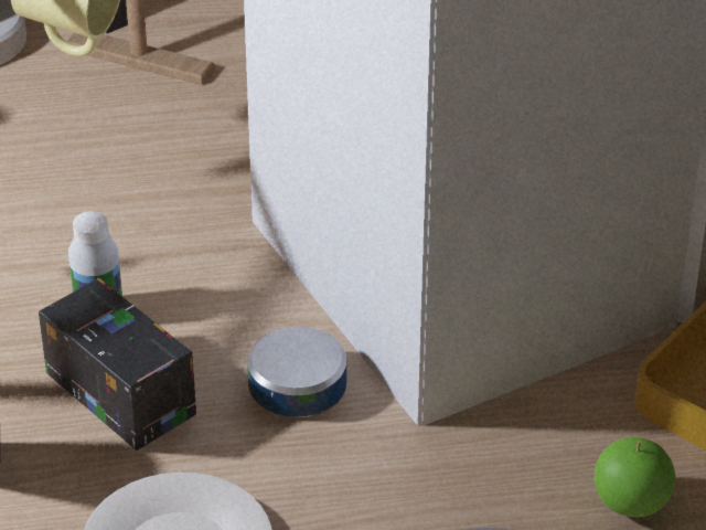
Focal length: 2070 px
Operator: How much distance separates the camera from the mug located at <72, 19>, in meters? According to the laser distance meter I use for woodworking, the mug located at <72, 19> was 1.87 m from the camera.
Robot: 1.87 m
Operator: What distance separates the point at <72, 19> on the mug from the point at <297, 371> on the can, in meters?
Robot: approximately 0.39 m
